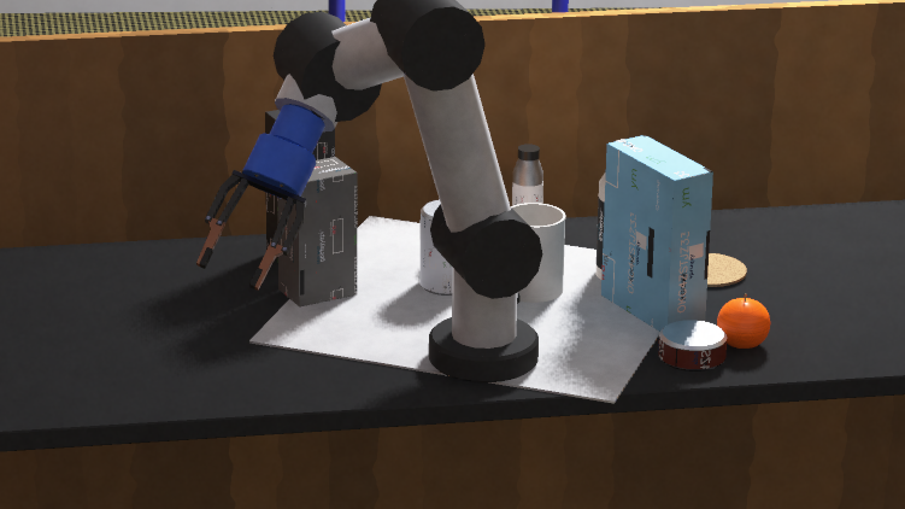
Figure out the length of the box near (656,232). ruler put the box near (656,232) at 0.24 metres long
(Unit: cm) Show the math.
Real size = 24.0 cm (your figure)
There's nothing to calculate: the length is 24.0 cm.
